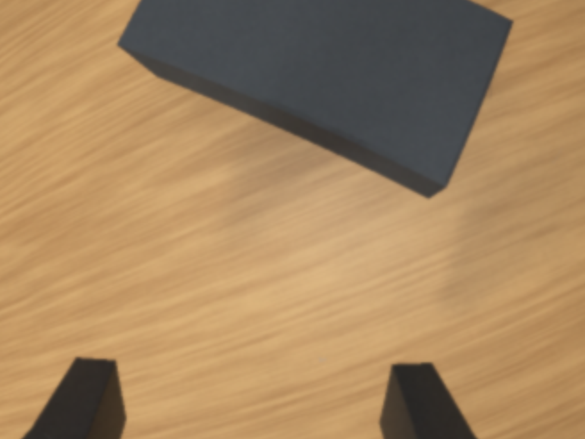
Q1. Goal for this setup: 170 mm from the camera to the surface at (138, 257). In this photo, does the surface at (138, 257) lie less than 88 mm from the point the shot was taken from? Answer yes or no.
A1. No.

